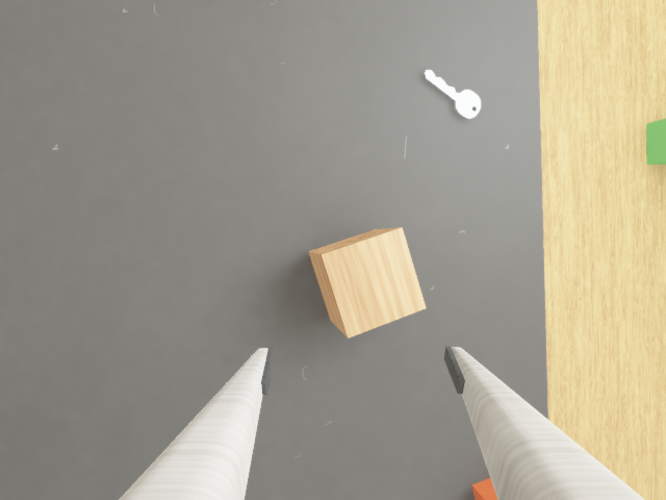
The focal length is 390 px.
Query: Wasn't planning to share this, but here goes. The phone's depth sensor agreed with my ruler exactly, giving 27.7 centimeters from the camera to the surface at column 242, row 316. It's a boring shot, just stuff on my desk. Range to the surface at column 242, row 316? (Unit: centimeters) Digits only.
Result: 27.7
